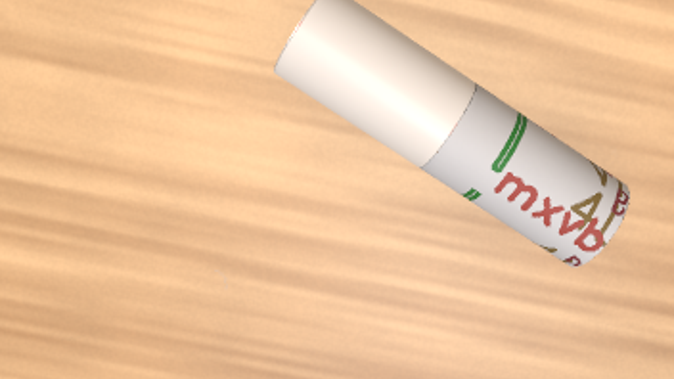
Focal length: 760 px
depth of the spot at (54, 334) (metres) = 0.16
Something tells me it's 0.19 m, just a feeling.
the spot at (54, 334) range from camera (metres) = 0.16
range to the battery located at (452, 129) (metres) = 0.13
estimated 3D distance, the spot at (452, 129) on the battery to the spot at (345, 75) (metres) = 0.02
